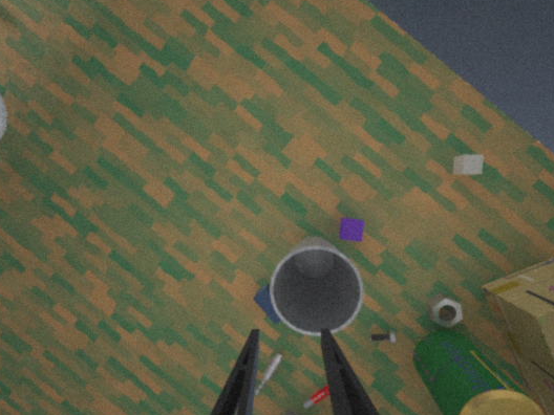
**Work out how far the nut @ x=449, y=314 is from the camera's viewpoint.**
approx. 311 mm

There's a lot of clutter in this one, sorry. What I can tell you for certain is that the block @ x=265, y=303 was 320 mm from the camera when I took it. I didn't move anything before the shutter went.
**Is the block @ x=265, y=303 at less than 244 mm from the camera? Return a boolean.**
false

